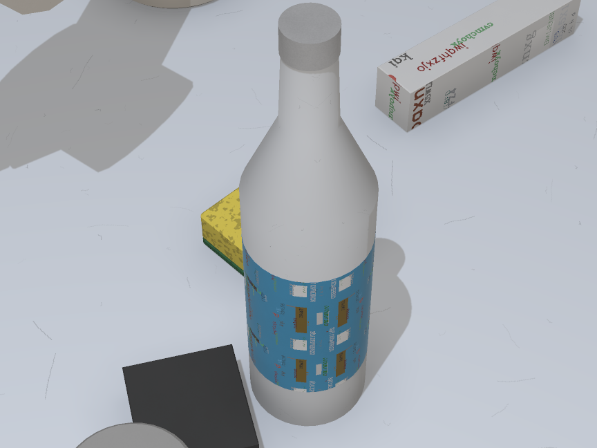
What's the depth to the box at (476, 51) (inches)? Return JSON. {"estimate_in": 37}
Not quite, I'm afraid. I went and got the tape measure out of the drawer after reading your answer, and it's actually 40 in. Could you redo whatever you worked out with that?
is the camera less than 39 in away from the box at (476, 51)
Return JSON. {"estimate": false}
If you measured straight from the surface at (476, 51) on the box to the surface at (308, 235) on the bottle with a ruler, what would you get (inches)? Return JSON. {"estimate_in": 16}
